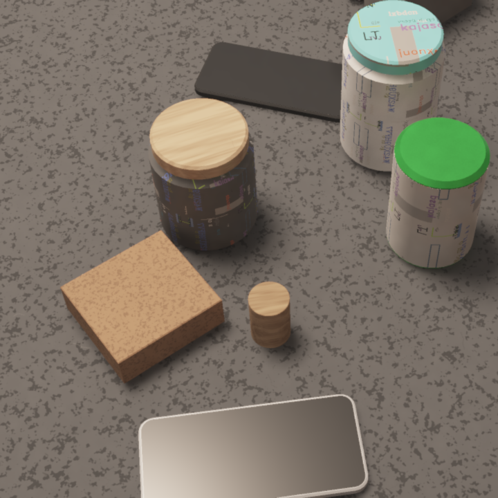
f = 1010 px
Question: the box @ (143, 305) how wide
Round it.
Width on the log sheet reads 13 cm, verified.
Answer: Measured across, the box @ (143, 305) comes to 13 cm.

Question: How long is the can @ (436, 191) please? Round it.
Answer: The span of the can @ (436, 191) along its longest direction is 17 cm.

